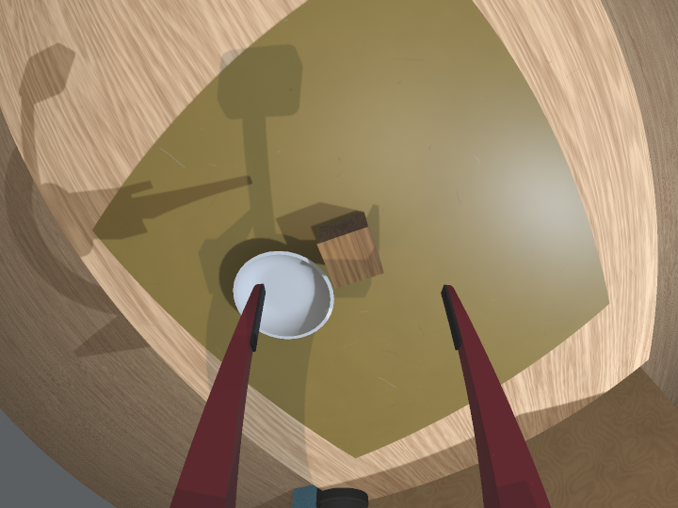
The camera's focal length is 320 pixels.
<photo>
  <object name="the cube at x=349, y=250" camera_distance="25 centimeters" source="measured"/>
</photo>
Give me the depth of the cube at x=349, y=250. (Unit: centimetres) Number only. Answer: 25
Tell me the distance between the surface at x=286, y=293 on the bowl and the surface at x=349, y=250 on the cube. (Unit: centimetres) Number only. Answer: 9.2
